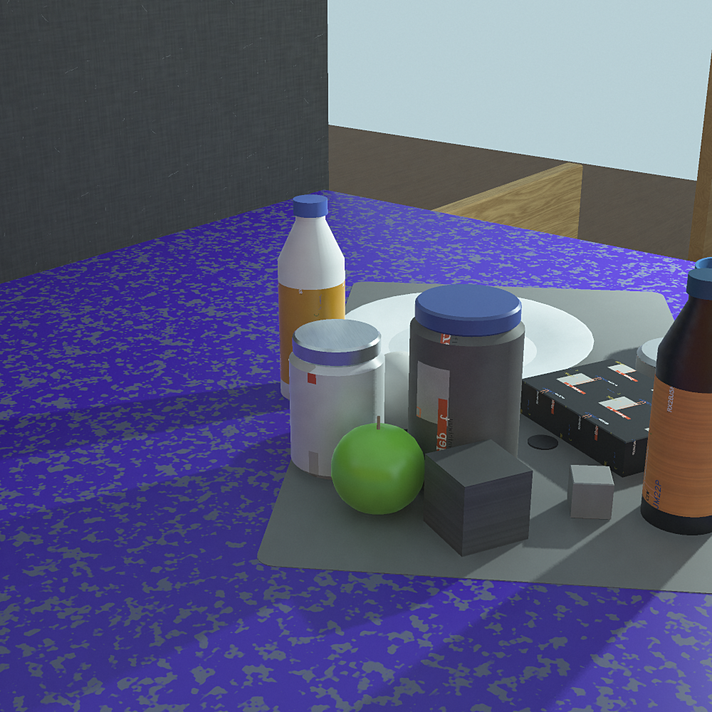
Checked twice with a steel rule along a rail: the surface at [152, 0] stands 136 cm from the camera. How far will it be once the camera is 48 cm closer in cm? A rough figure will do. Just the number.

88

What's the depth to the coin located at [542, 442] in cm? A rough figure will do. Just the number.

91

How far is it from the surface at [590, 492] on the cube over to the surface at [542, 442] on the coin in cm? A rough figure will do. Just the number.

12

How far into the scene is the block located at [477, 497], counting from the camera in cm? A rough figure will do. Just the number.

74

